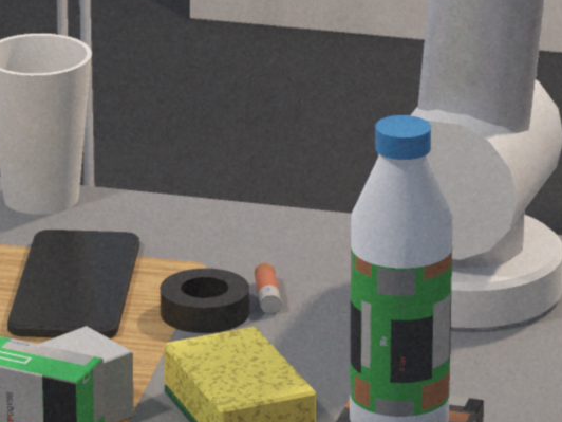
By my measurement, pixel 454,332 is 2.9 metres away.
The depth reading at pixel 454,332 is 2.9 metres.
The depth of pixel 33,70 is 3.1 metres.
